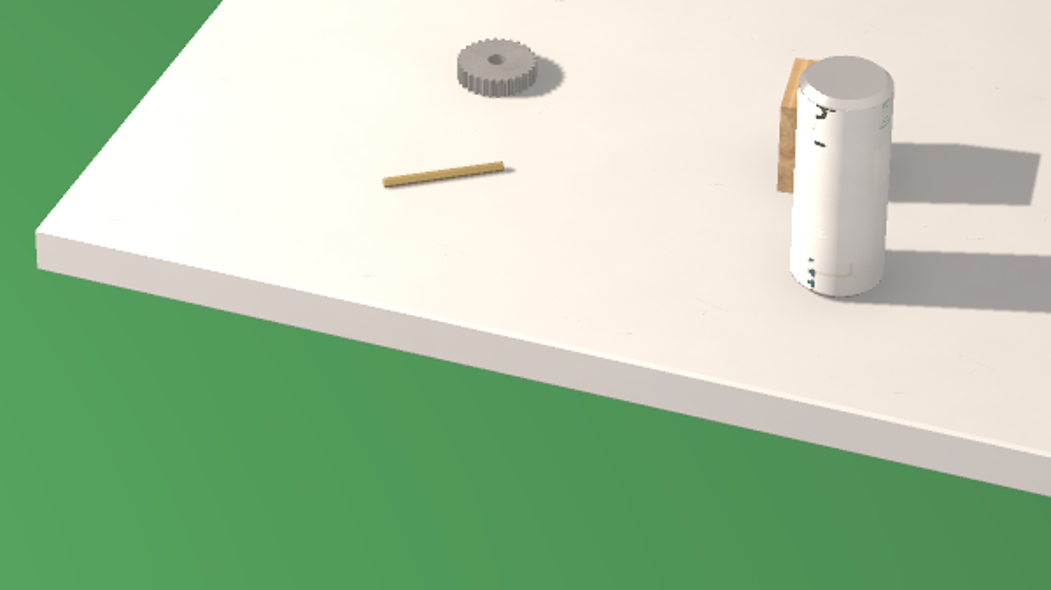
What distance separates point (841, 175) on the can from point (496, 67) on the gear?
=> 1 foot
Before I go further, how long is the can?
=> 0.5 feet
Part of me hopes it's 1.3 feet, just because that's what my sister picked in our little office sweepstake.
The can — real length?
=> 0.5 feet
